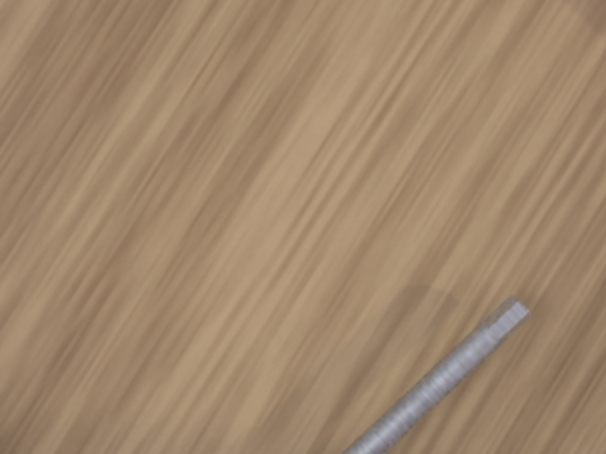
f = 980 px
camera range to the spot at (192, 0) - 9.8in.
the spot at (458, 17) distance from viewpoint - 9.8in.
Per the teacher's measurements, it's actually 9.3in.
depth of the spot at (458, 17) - 9.3in.
